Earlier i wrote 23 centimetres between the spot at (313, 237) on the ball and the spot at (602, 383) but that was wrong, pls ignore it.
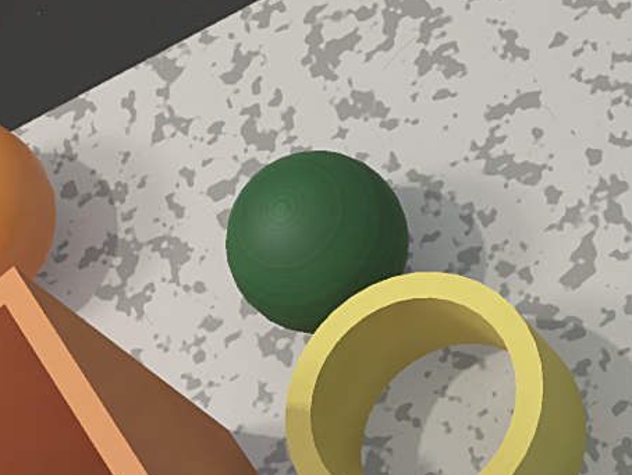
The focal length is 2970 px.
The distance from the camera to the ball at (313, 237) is 104.5 centimetres.
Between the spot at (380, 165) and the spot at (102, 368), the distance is 19.2 centimetres.
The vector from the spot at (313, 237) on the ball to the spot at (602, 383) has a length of 11.5 centimetres.
